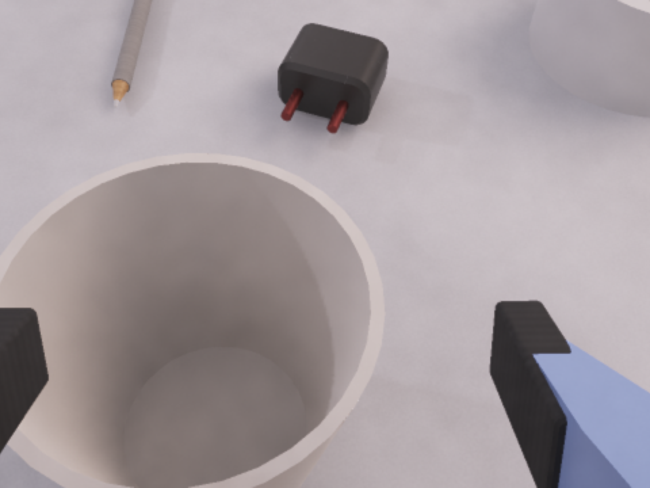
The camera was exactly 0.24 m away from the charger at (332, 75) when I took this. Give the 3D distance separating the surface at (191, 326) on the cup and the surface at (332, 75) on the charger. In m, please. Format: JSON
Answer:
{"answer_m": 0.103}
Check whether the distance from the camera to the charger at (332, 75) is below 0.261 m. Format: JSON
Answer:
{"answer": true}
